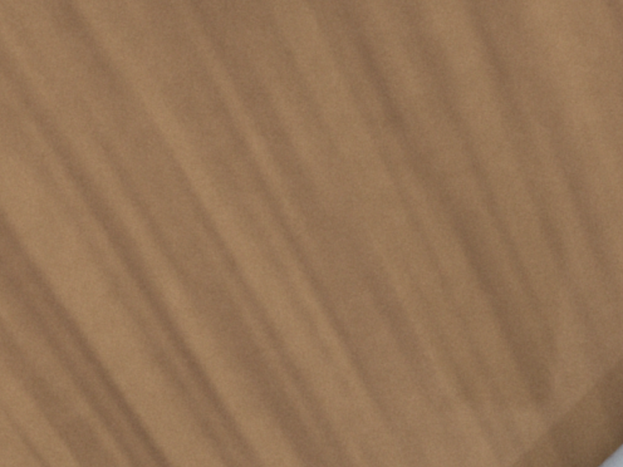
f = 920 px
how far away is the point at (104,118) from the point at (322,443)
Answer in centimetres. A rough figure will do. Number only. 5
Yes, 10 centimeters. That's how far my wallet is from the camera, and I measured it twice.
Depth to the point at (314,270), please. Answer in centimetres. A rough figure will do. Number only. 11
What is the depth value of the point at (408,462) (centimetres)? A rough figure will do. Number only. 13
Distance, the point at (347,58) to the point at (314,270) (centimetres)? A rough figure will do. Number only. 3
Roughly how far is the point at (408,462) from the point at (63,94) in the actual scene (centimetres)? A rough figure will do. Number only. 7
